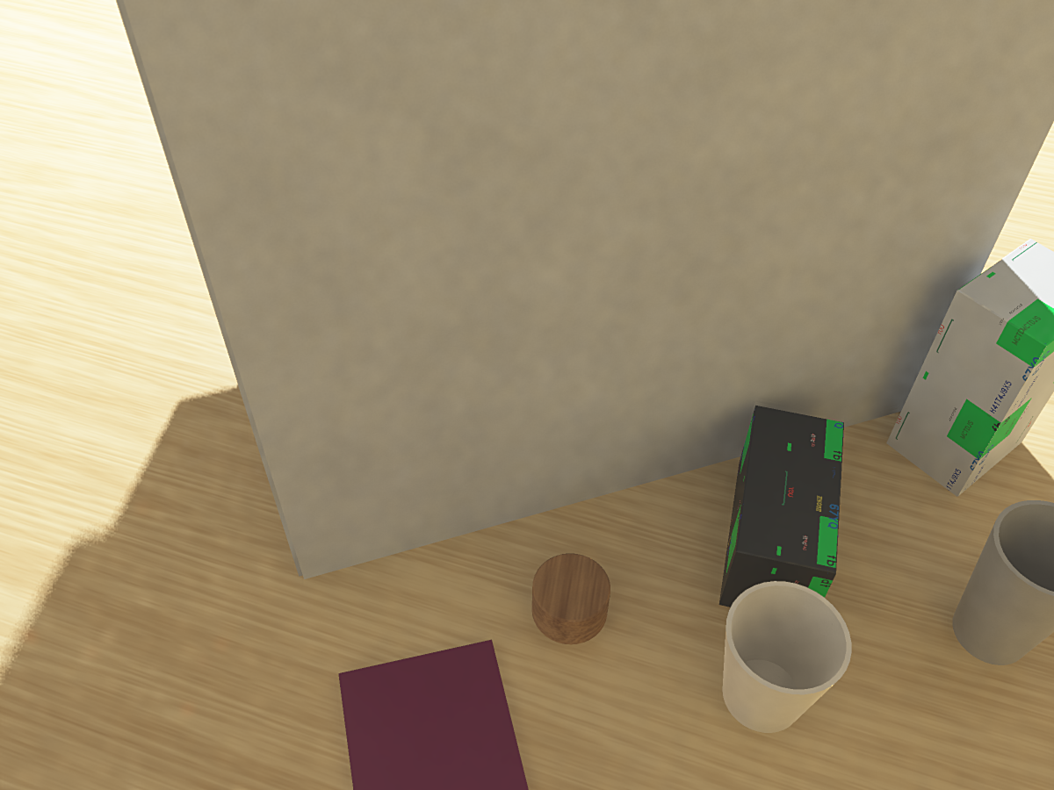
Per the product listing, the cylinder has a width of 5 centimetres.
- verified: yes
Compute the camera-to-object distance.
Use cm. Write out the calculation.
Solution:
Actual size ≈ 5.0 cm (from the question)
Opposite edges: (533, 597), (609, 600)
Size in the image = √((609 − 533)² + (600 − 597)²) = 76 px
Focal length ≈ 970 px
Distance from the camera = focal length × actual size ÷ size in the image = 970 × 5.0 ÷ 76 = 63.8 cm
